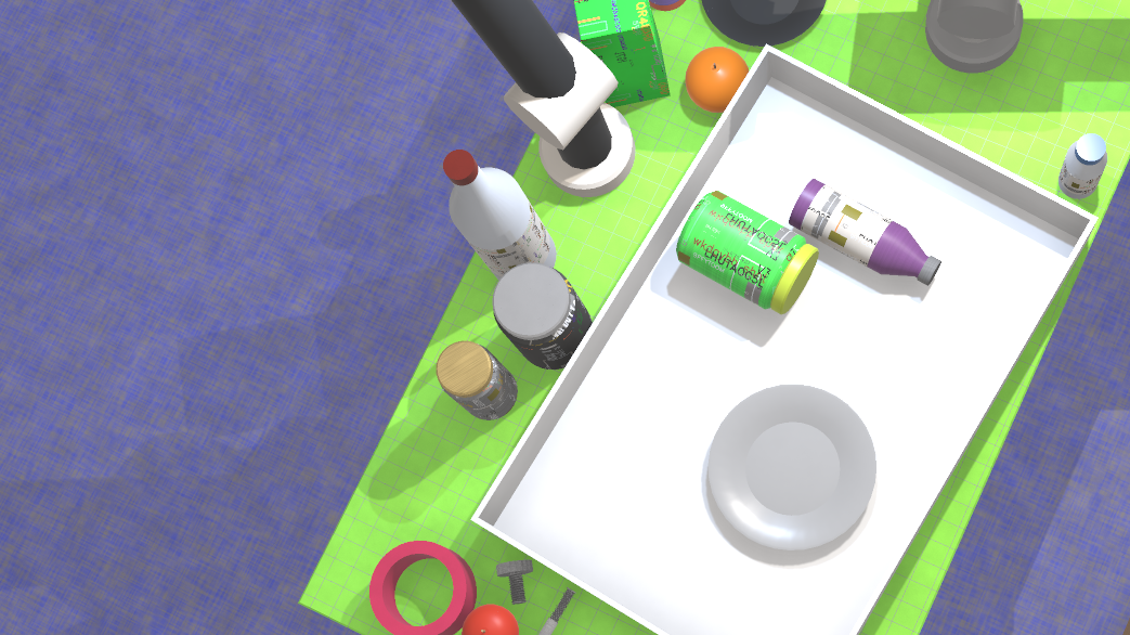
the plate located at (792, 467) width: 0.18m
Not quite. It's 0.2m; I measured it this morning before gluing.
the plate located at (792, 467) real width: 0.2m
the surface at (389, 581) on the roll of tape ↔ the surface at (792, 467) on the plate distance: 0.51m
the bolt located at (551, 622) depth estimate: 1.96m
